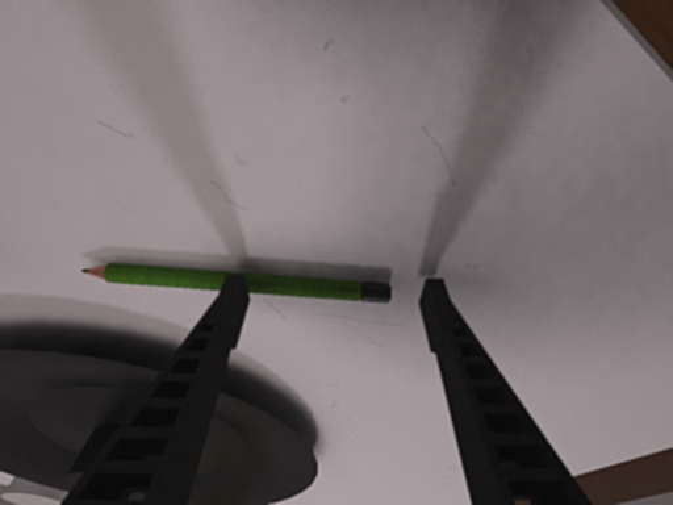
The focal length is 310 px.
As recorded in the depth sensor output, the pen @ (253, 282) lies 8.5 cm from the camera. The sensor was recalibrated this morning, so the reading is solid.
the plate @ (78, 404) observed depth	13.8 cm
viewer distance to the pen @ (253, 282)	8.5 cm
